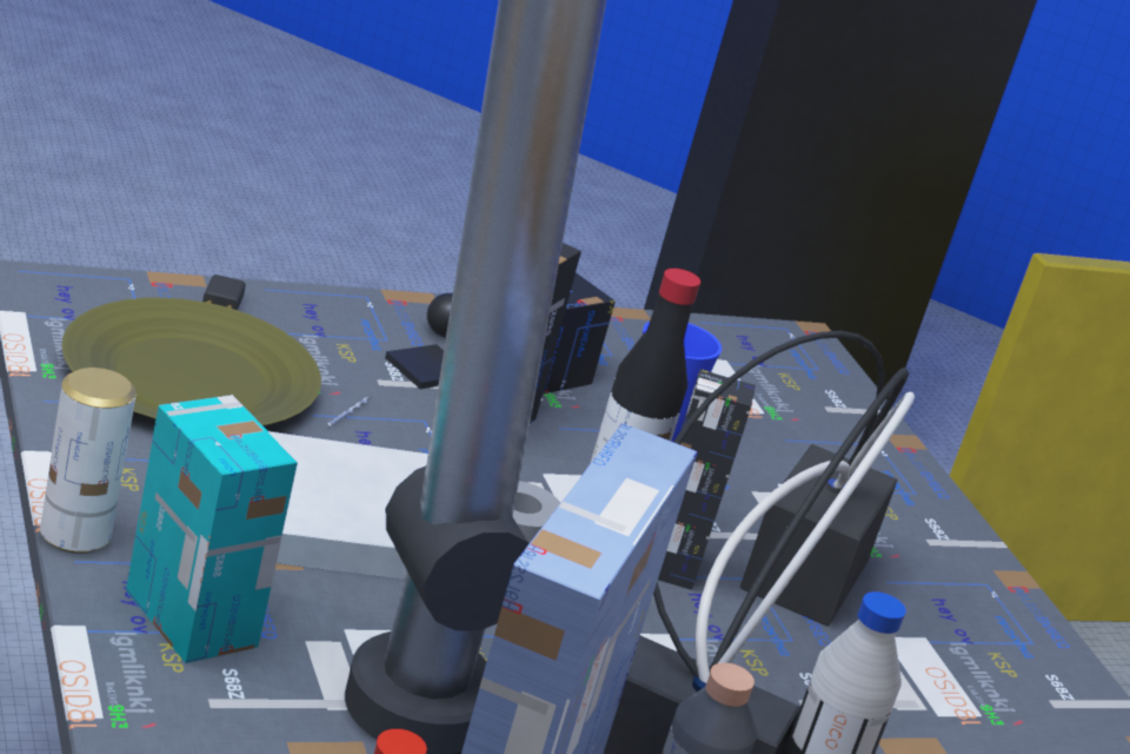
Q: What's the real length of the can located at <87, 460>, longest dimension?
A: About 14 centimeters.
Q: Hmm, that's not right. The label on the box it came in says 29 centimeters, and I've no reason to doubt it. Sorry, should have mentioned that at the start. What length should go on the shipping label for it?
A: 29 centimeters.
